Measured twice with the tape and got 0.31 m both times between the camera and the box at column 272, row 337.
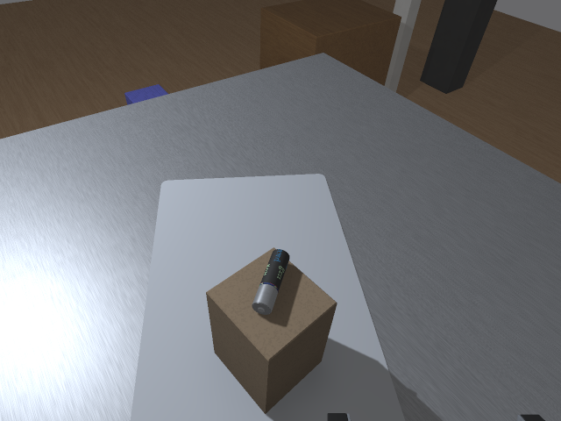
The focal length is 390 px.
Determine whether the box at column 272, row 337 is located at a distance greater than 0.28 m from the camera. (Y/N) Y.
